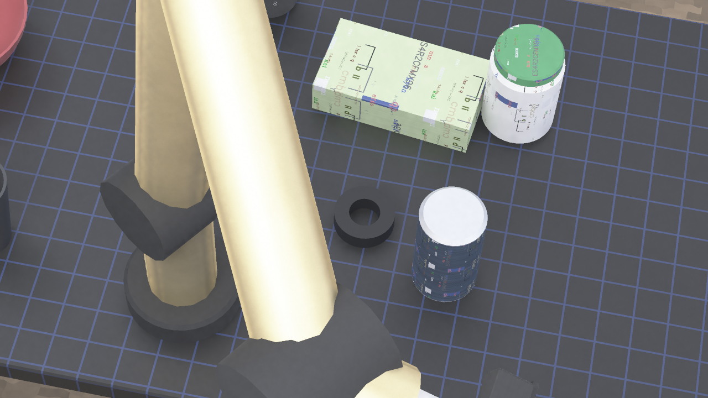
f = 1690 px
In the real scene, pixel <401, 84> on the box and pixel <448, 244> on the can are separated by 9.8 inches, point to point.
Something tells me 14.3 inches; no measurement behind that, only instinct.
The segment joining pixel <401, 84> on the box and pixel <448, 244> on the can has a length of 9.8 inches.
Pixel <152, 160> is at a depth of 55.6 inches.
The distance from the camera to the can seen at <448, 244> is 62.9 inches.
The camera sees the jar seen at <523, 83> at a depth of 67.2 inches.
